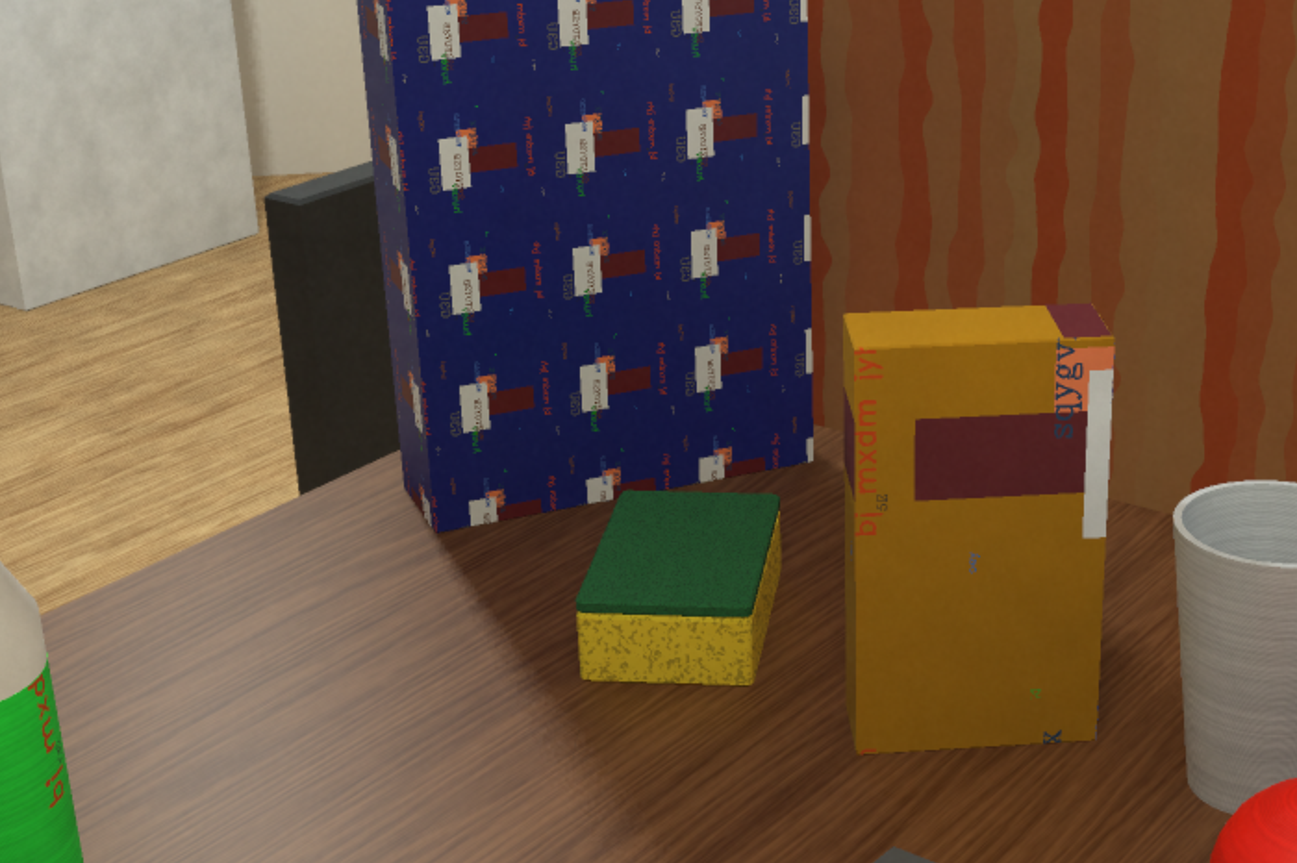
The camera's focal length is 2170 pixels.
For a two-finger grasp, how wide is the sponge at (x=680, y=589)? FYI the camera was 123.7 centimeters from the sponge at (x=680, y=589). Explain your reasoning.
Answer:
Depth = 123.7 cm (from the question)
Opposite edges: (583, 584), (775, 591)
Apparent size = √((775 − 583)² + (591 − 584)²) = 192 px
True size = depth × apparent size ÷ focal length = 123.7 × 192 ÷ 2170 = 10.9 cm
